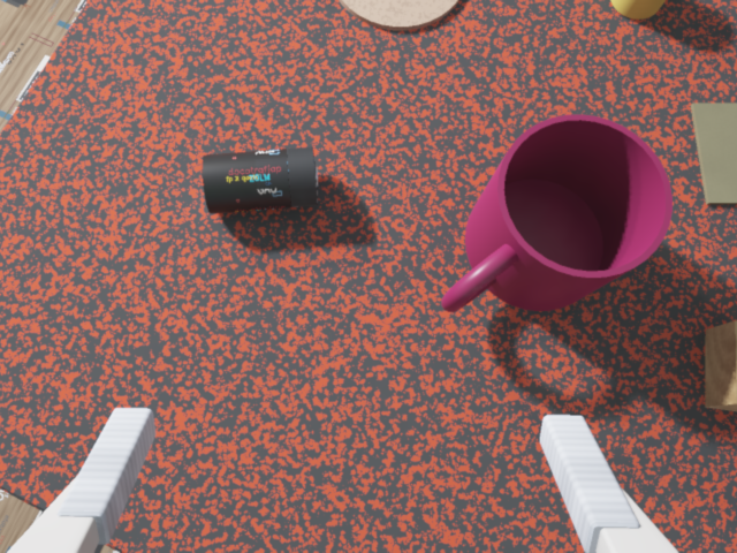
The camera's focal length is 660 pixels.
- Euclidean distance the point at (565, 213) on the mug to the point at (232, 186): 191 mm
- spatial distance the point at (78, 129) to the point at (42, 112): 26 mm
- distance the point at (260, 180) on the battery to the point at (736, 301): 275 mm
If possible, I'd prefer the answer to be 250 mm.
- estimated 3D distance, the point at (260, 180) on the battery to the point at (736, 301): 275 mm
